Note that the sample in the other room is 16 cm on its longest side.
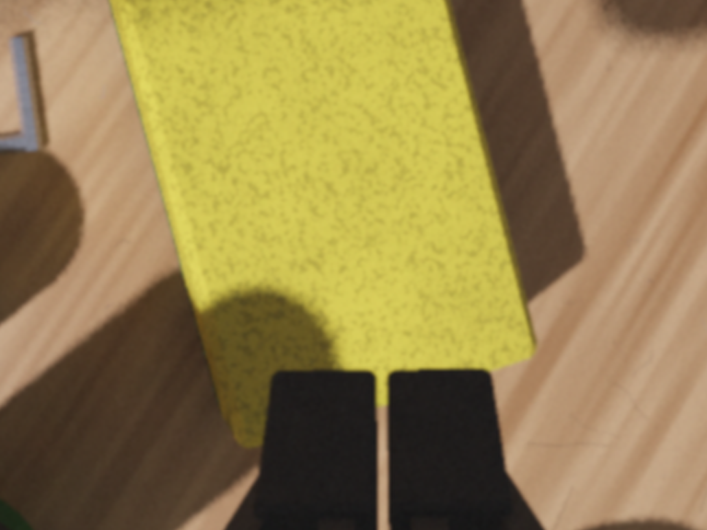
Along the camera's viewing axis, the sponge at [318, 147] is 21.9 cm out.
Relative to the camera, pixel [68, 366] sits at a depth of 24.3 cm.
